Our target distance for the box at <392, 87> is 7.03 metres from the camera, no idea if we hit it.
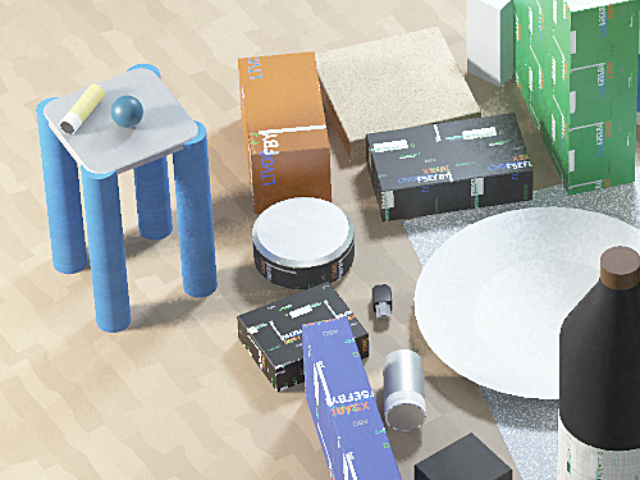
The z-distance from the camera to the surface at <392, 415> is 3.21 metres.
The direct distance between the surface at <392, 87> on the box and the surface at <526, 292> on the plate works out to 0.26 metres.
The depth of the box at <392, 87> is 3.49 metres.
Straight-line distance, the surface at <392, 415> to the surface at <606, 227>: 0.28 metres.
